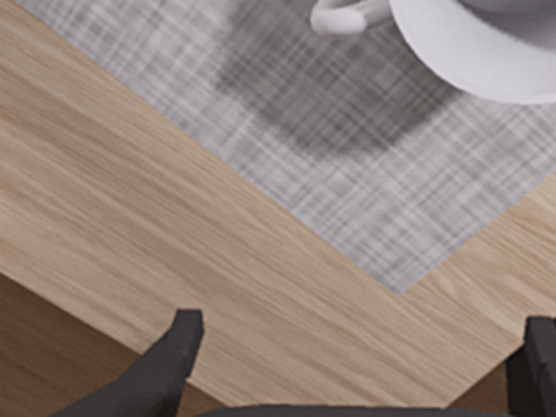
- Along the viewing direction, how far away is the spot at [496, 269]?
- about 35.8 cm
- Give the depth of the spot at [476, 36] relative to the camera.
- about 25.3 cm
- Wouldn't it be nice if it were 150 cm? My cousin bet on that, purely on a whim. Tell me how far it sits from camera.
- about 25.3 cm
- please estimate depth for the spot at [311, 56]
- about 31.8 cm
